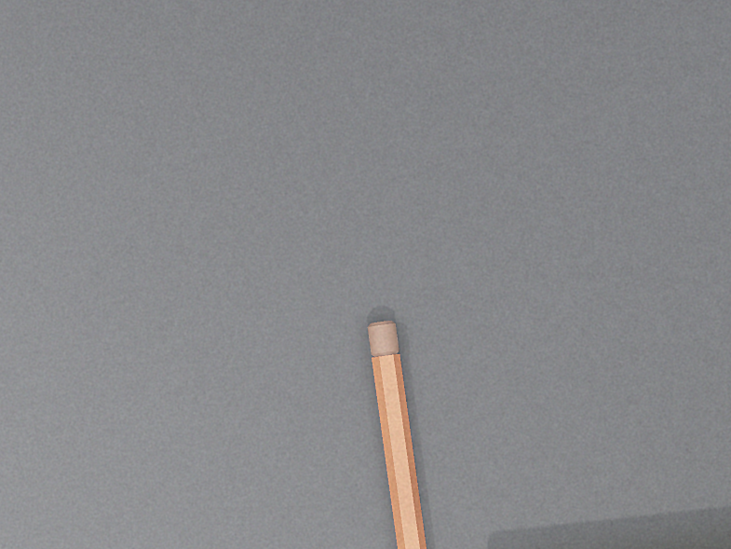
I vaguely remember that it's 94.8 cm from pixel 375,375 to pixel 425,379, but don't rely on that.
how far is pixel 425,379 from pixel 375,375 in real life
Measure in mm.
15
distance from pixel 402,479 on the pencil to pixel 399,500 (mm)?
6
